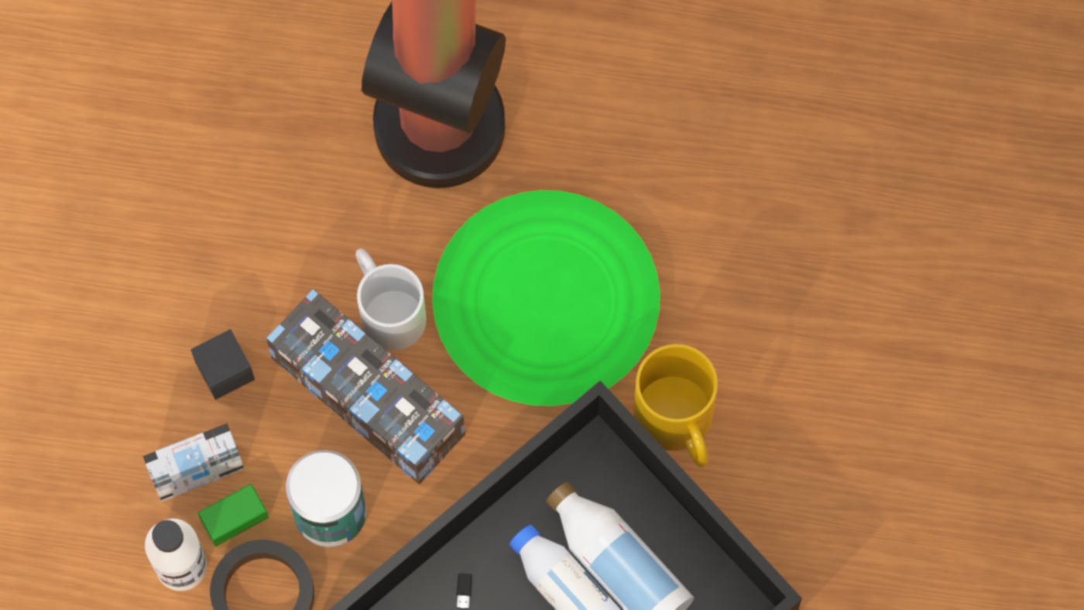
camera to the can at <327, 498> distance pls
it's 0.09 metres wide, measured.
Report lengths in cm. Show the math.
Physical size = 9.0 cm (from the question)
Edge pixels: (290, 506), (363, 490)
Apparent size = sqrt((363 - 290)**2 + (506 - 490)**2) = 75 px
Focal length ~ 3170 px
Depth = focal length * physical size / apparent size = 3170 * 9.0 / 75 = 380.4 cm
